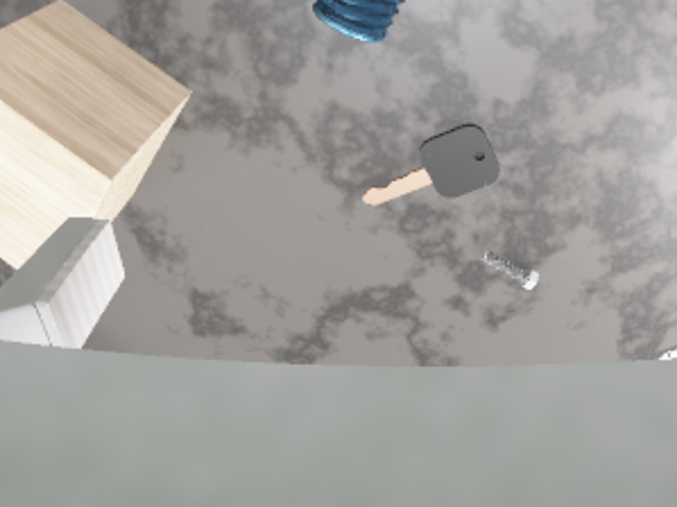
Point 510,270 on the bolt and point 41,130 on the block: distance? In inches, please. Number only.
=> 7.2
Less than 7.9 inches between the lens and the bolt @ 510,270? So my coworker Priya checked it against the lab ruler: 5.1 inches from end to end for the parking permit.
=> No.
